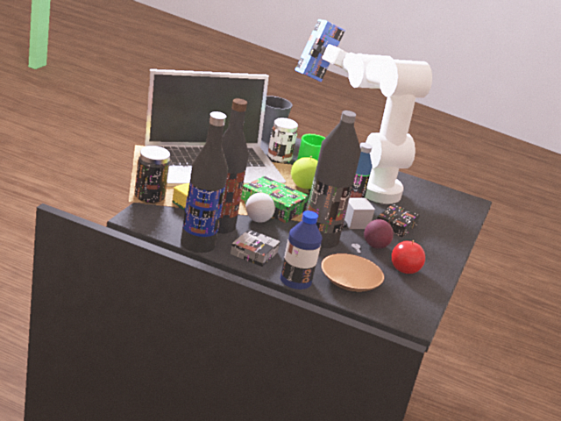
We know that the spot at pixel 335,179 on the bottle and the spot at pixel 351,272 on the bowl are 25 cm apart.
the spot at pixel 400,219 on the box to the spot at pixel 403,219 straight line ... 1 cm
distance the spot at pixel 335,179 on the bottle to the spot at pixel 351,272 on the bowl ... 25 cm
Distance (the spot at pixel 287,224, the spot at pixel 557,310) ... 188 cm
